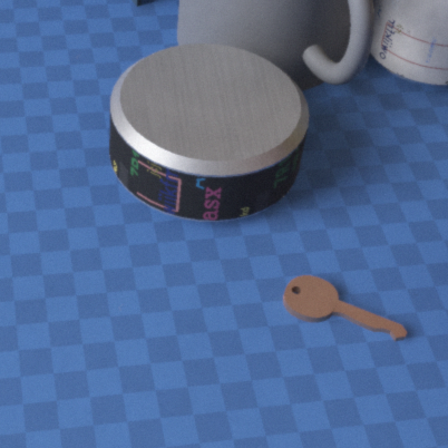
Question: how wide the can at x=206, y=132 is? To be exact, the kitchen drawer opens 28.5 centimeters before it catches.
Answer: 8.2 centimeters

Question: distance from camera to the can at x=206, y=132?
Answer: 42.3 centimeters

